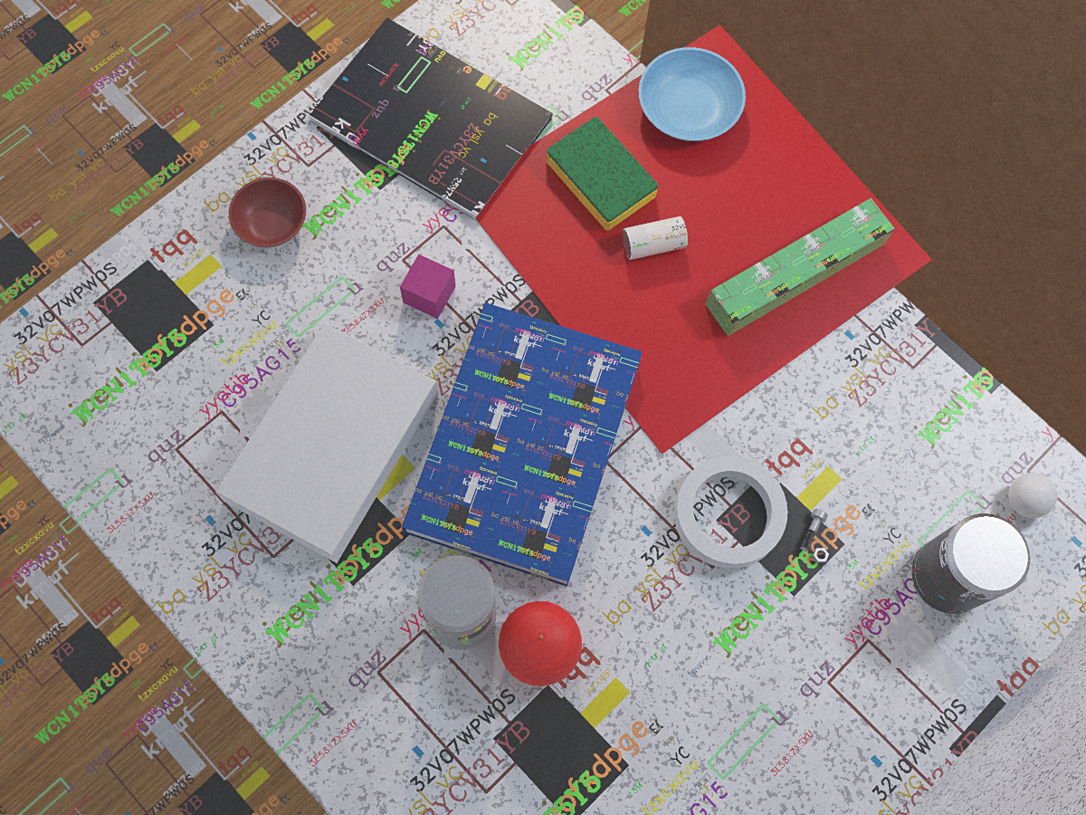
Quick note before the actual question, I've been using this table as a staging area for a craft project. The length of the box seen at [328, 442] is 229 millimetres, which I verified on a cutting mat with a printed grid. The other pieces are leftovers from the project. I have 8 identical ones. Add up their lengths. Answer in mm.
1832 millimetres
